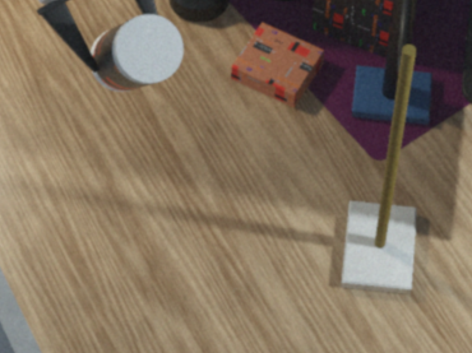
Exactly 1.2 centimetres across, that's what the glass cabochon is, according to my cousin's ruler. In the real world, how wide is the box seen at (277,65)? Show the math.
Depth ≈ 196.8 cm
Opposite edges: (243, 49), (311, 80)
Size in pixels = √((311 - 243)² + (80 - 49)²) = 75 px
Focal length ≈ 1600 px
True size = depth × size in pixels / focal length = 196.8 × 75 / 1600 = 9.2 cm
